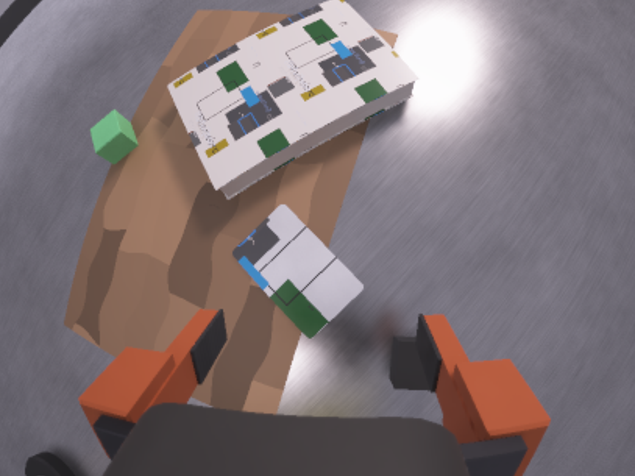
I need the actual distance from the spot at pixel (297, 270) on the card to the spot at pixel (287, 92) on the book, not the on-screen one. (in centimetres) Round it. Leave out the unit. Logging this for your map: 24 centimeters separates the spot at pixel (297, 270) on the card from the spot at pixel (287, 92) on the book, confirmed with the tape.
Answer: 24
